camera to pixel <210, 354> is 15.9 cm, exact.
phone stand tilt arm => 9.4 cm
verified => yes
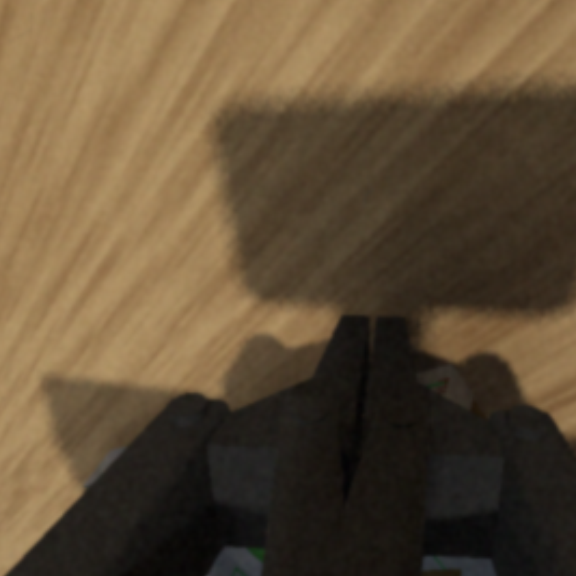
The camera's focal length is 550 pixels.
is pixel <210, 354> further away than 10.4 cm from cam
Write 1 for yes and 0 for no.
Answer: 1
